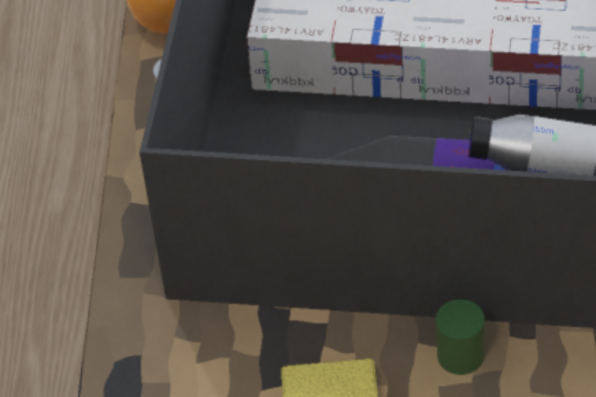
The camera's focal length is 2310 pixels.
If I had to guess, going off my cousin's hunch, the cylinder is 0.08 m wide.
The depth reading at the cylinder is 1.63 m.
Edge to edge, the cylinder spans 0.03 m.
